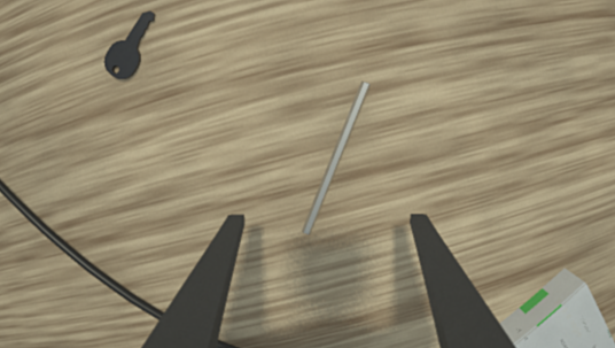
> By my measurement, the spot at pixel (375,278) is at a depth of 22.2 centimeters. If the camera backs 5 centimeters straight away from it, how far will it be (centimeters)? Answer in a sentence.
Going by the figure you gave, it's 27.2 centimeters.
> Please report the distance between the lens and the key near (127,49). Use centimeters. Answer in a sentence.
Measured from the camera, the key near (127,49) is 19.4 centimeters away.
